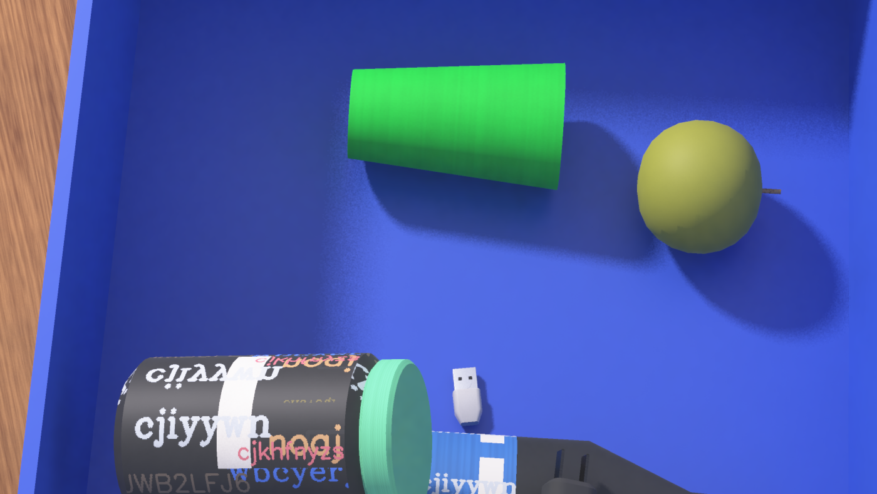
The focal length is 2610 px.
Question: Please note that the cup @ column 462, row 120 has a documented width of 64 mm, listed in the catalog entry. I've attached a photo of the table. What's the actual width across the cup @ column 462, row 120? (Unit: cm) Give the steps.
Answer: Physical span = 6.4 cm, as given
Answer: 6.4 cm
